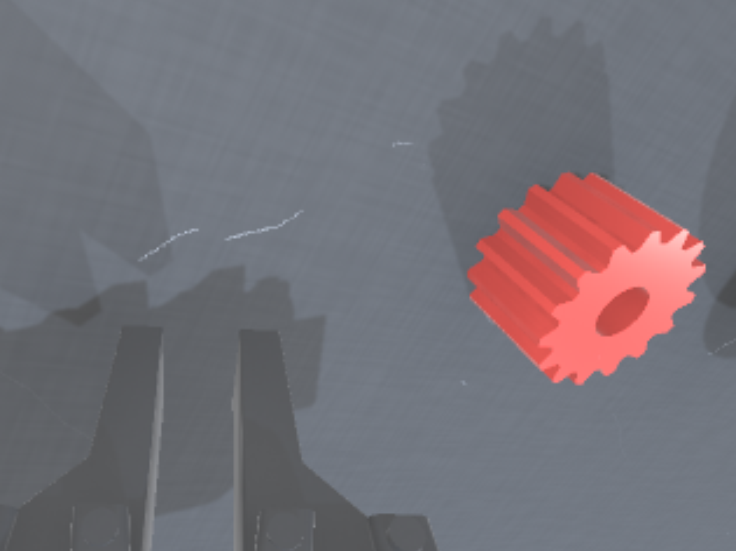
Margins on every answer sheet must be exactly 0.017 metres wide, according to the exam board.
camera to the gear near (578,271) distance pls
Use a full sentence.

The camera is separated from the gear near (578,271) by 0.135 metres.

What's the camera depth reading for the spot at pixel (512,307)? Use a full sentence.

The spot at pixel (512,307) is at a depth of 0.146 metres.

